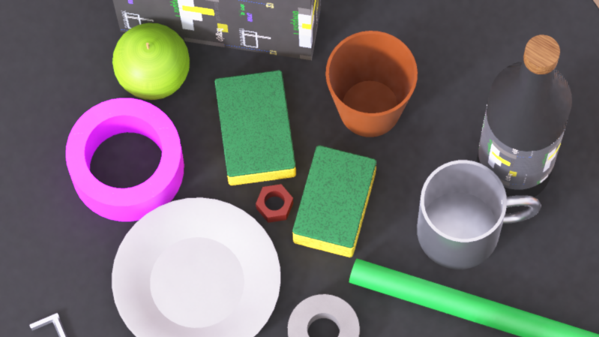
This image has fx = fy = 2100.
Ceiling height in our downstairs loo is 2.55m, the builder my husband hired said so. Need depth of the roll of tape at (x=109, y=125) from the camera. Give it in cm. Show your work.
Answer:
Actual size ≈ 11.1 cm
Edge pixels: (71, 177), (179, 141)
Size in the image = √((179 − 71)² + (177 − 141)²) = 114 px
Distance from the camera = focal length × actual size / size in the image = 2100 × 11.1 / 114 = 204.5 cm
